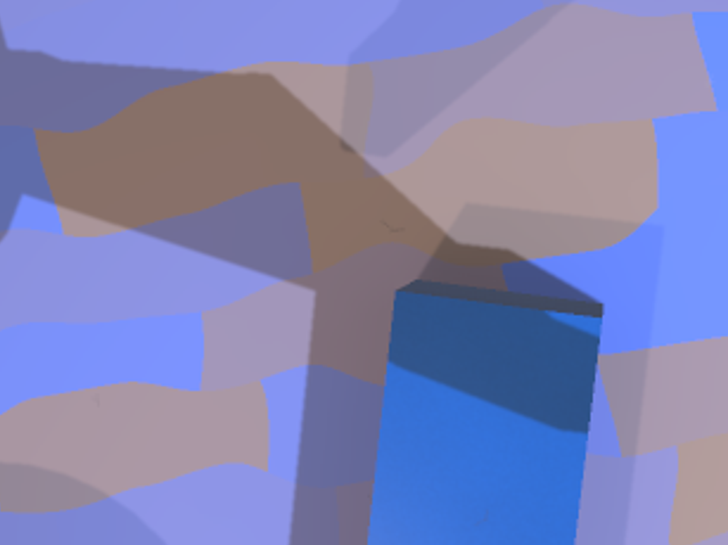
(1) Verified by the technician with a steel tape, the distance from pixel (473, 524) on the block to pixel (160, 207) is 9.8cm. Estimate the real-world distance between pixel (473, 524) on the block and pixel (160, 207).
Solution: 9.8cm
